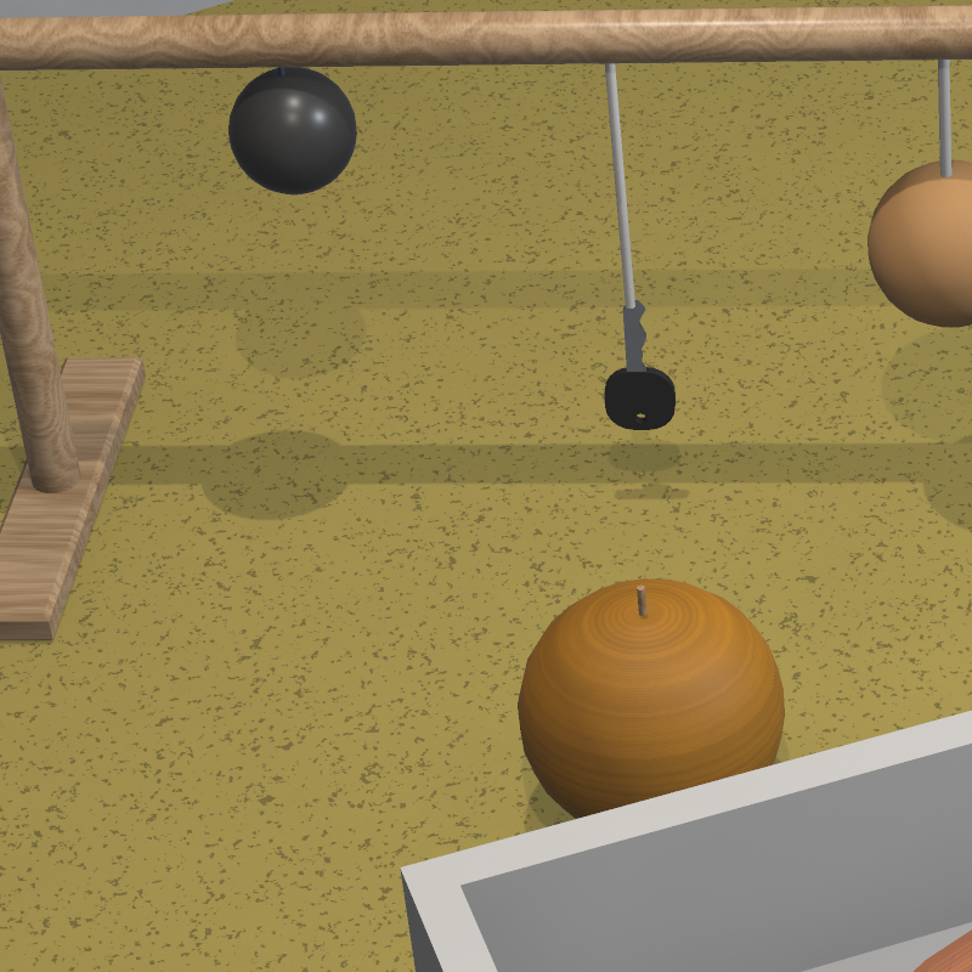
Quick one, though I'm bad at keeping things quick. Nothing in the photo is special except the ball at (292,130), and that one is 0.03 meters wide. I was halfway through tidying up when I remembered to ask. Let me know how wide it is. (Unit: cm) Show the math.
Actual size ≈ 3.0 cm (from the question)
Answer: 3.0 cm
